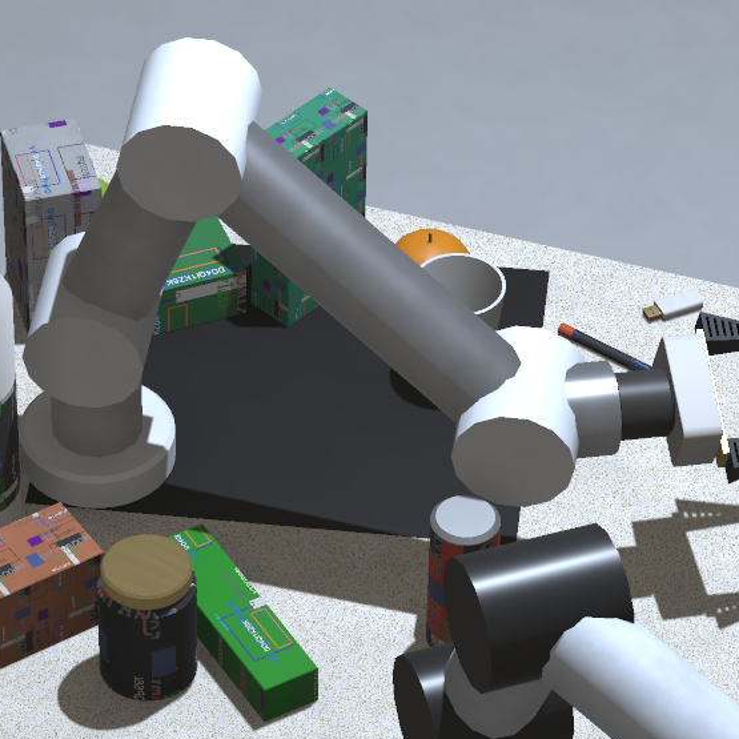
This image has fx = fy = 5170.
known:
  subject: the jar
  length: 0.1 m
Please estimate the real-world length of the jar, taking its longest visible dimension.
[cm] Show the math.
Actual size = 10.0 cm (from the question)
No estimate is needed, so the answer is 10.0 cm.
